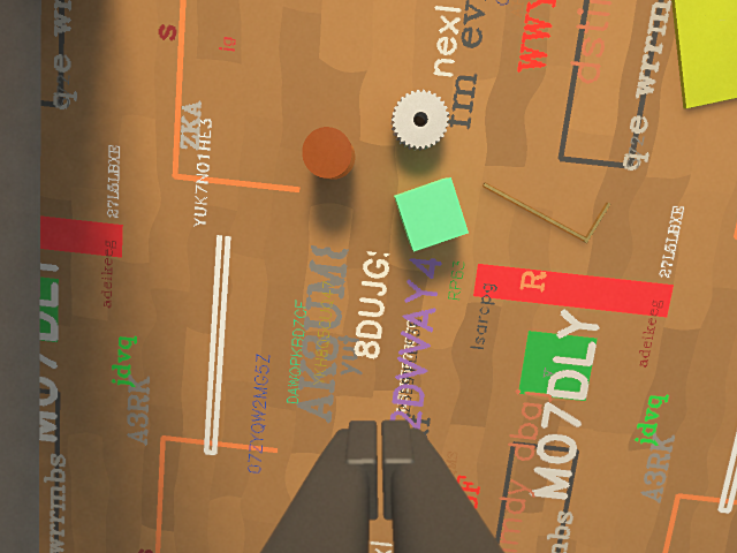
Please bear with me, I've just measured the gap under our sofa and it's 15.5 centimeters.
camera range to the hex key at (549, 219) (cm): 32.2
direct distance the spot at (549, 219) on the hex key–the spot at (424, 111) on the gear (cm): 10.7
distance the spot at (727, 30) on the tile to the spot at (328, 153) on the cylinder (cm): 25.1
